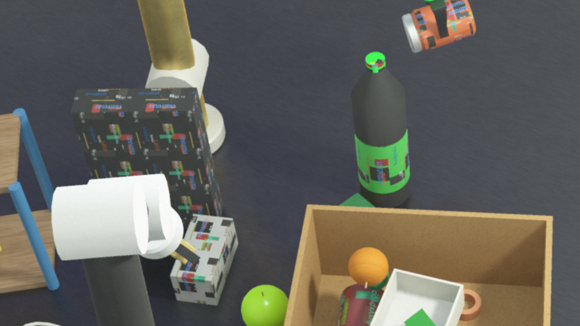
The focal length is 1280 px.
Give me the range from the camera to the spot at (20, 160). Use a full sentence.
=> The camera is separated from the spot at (20, 160) by 2.39 m.
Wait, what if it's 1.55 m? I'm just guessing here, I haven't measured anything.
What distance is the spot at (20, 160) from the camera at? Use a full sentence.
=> The depth at the spot at (20, 160) is 2.39 m.
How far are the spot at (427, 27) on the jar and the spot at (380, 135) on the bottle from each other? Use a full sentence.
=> The Euclidean distance from the spot at (427, 27) on the jar to the spot at (380, 135) on the bottle measures 0.19 m.
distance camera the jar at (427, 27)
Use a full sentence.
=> Measured from the camera, the jar at (427, 27) is 2.07 m away.
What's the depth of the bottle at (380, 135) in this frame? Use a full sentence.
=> The range from the camera to the bottle at (380, 135) is 2.08 m.
